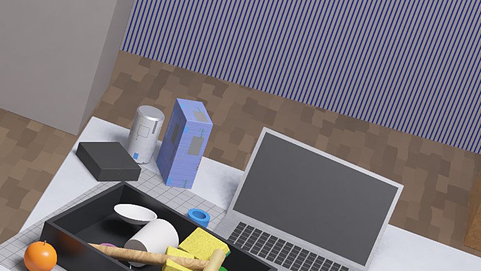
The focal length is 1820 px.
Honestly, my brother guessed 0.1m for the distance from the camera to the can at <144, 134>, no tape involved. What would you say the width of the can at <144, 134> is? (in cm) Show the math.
Depth ~ 414.8 cm
Edge pixels: (130, 130), (157, 139)
Size in pixels = sqrt((157 - 130)**2 + (139 - 130)**2) = 28 px
Actual size = depth * size in pixels / focal length = 414.8 * 28 / 1820 = 6.4 cm
